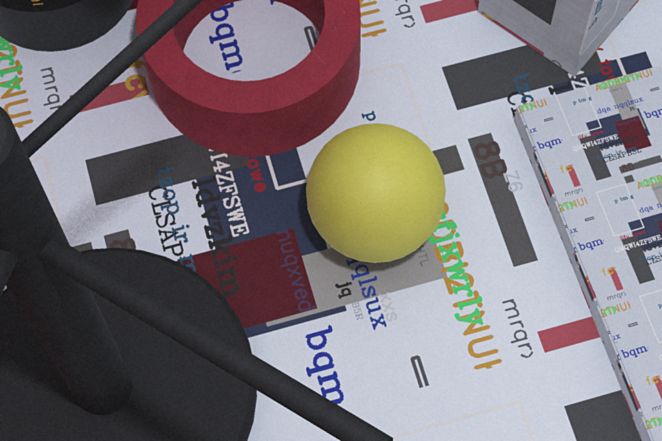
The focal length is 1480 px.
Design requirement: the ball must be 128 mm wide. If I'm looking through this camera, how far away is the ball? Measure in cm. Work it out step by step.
True size ≈ 6.5 cm
Edges: (306, 192), (445, 192)
Size in pixels = 445 - 306 = 139 px
Depth = focal length · true size / size in pixels = 1480 · 6.5 / 139 = 69.2 cm
